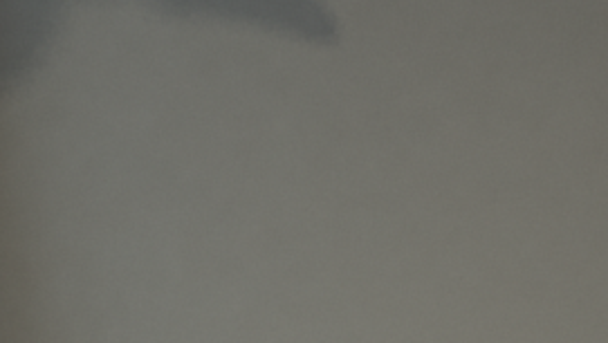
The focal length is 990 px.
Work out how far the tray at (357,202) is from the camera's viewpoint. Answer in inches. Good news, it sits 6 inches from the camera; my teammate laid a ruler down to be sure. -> 6
